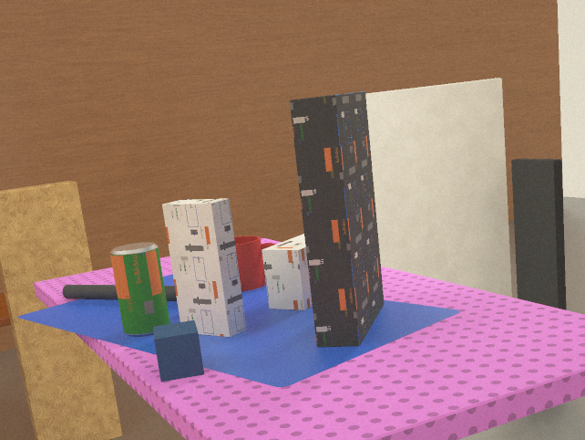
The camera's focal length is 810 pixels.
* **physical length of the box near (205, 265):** 183mm
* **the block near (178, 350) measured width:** 48mm
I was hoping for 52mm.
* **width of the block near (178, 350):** 48mm
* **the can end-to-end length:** 127mm
